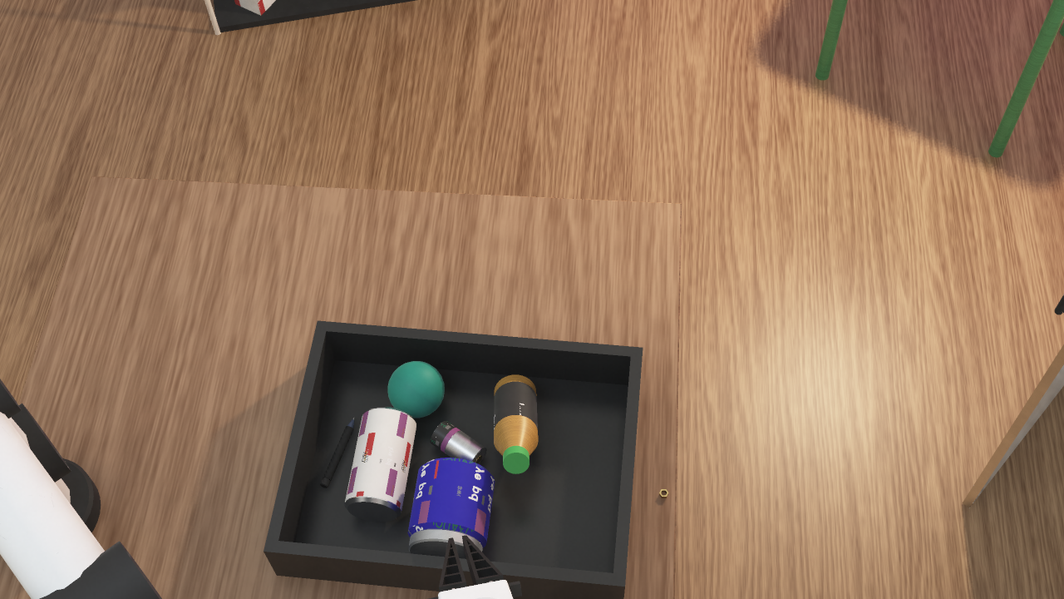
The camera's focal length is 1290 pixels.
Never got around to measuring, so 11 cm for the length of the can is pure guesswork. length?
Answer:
13 cm
